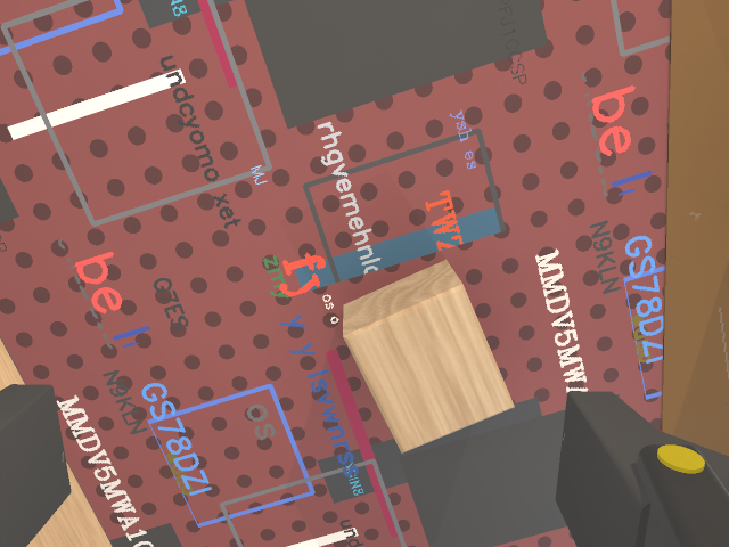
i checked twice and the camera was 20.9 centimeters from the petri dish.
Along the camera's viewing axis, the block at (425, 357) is 16.7 centimeters out.
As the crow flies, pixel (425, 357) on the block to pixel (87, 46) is 14 centimeters.
